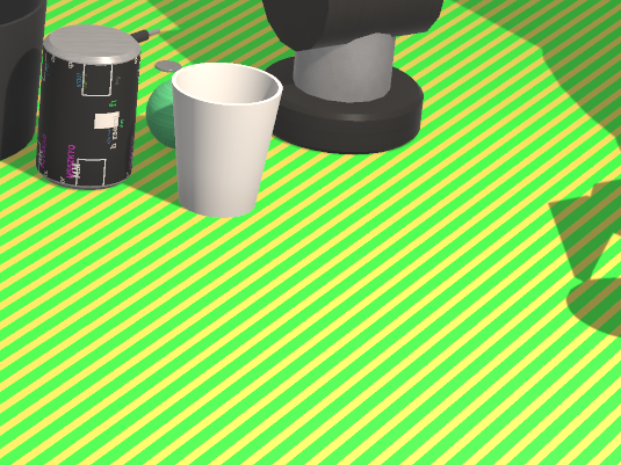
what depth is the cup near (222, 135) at 2.44 m
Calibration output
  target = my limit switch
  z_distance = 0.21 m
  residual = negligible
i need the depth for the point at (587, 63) 2.84 m
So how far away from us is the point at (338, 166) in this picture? 2.58 m
